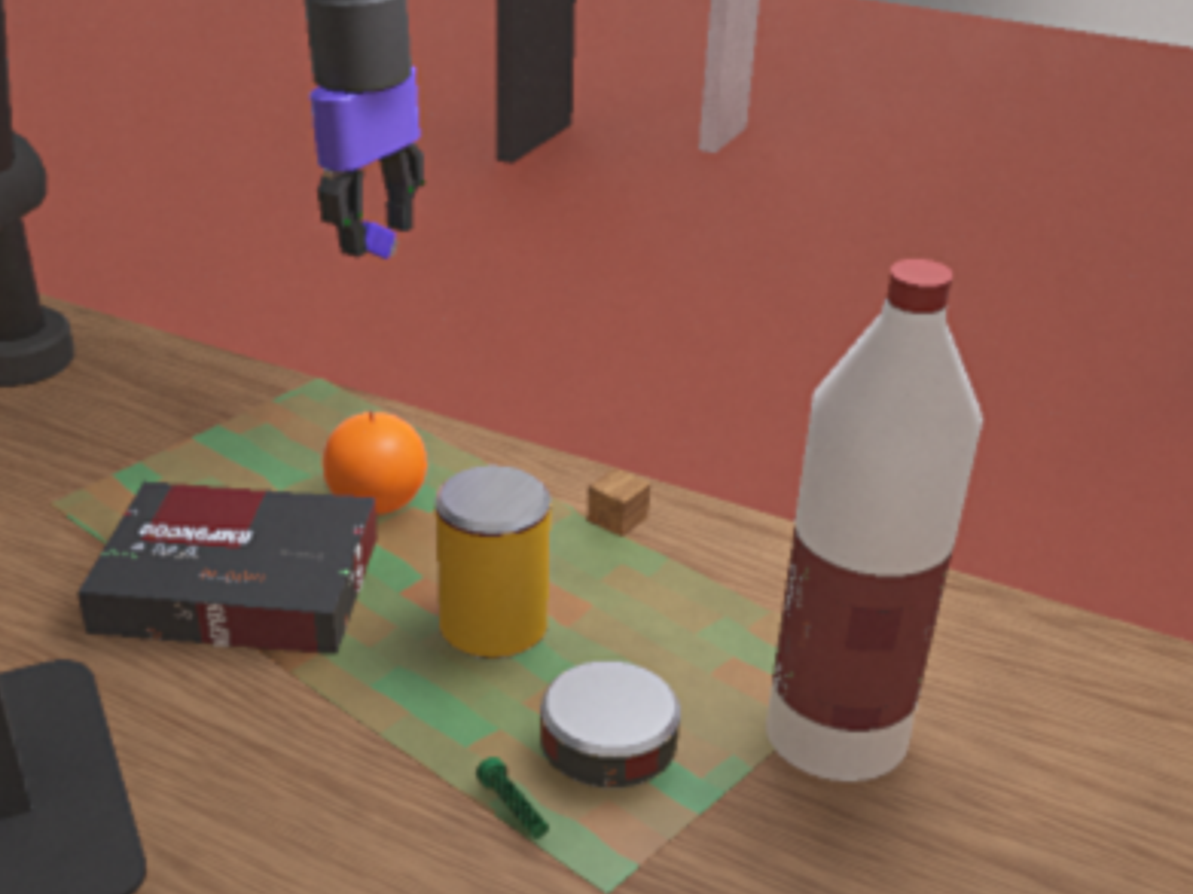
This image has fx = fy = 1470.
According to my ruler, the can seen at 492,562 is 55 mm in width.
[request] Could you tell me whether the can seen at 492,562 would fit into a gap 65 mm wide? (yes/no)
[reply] Yes.
